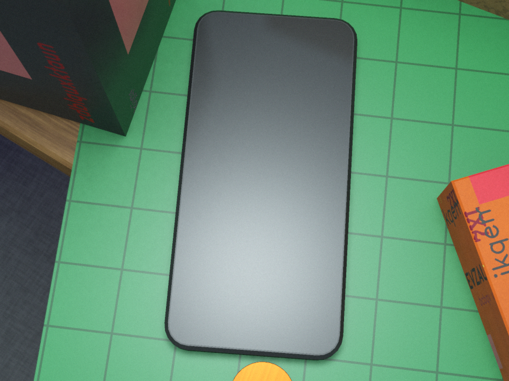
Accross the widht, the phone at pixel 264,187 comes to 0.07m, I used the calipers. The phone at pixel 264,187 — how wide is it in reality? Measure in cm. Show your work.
Physical size = 7.0 cm (your figure)
No estimate is needed, so the answer is 7.0 cm.
